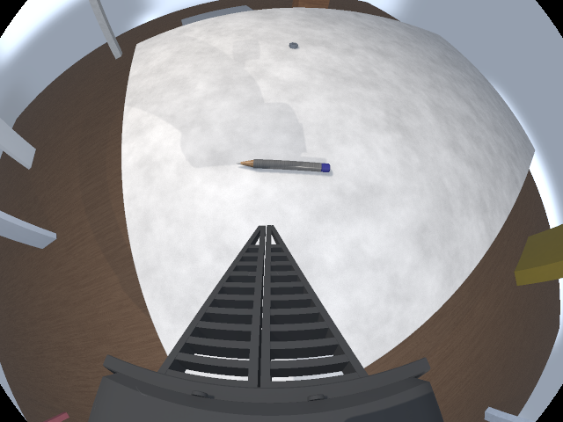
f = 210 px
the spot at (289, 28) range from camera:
36.8cm.
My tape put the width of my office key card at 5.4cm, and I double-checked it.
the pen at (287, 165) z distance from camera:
22.5cm.
